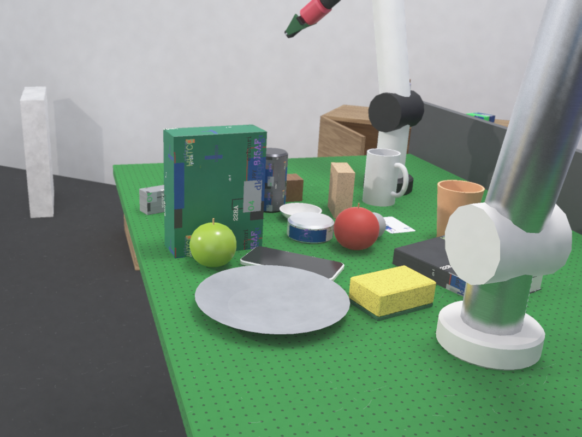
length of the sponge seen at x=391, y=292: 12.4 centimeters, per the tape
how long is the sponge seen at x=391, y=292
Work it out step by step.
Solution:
Real span = 12.4 cm (as stated)
No estimate is needed, so the answer is 12.4 cm.
